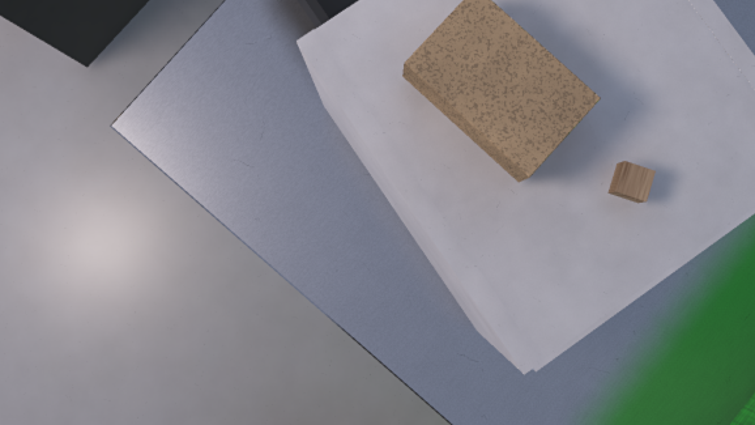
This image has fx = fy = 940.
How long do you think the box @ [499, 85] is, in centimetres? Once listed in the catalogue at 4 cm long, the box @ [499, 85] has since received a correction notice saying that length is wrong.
My estimate is 12.3 cm.
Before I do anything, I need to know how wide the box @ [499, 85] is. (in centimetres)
roughly 8.6 cm
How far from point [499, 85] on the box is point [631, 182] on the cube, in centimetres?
It's about 13 cm.
